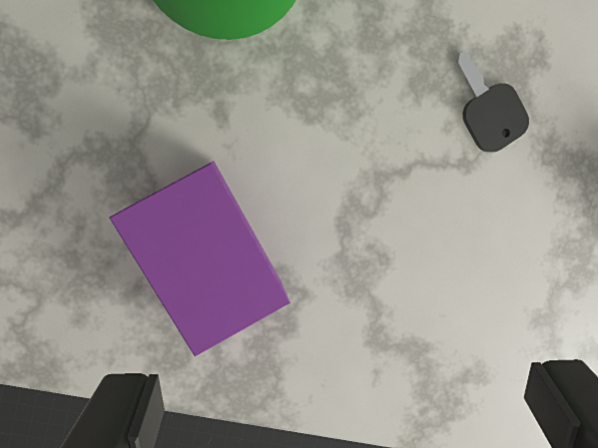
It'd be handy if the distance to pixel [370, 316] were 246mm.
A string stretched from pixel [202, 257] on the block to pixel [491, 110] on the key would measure 141mm.
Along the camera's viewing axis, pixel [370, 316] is 234mm out.
